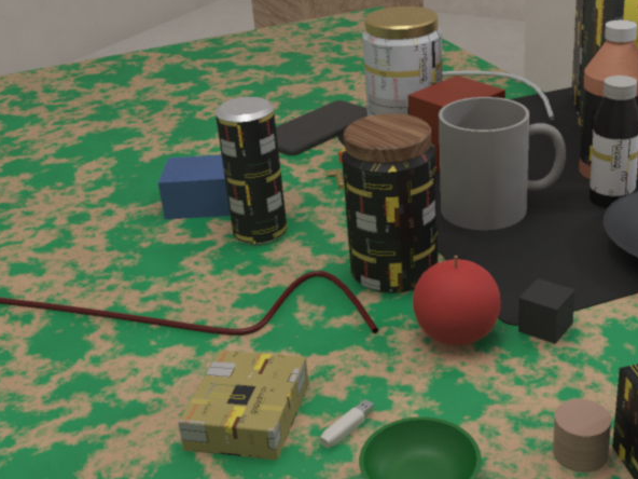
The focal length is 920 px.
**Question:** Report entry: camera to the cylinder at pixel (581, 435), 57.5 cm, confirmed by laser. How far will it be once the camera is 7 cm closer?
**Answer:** That would be 50.5 cm.

